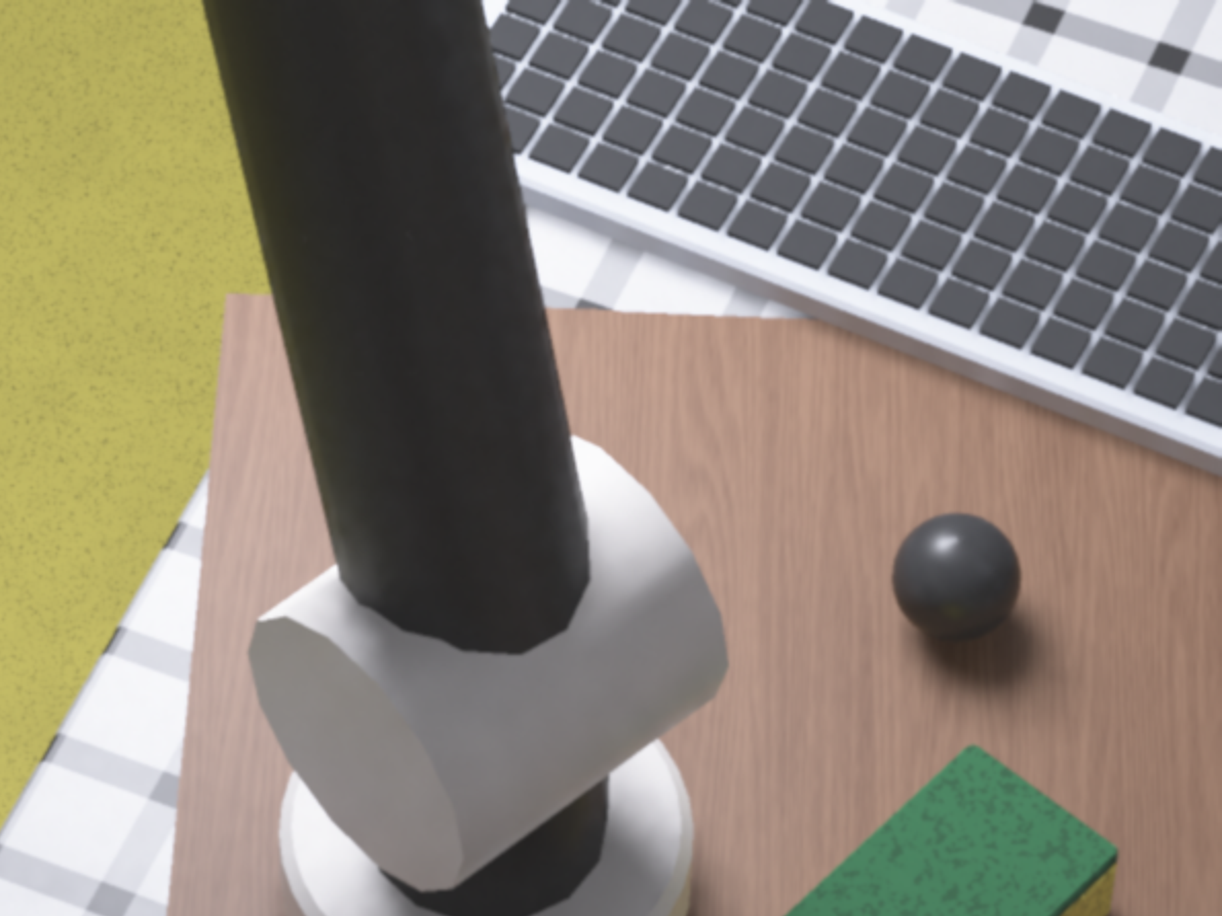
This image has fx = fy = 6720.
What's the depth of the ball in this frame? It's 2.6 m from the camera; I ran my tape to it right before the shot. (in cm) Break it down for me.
Distance = 260.0 cm, as given
No estimate is needed, so the answer is 260.0 cm.
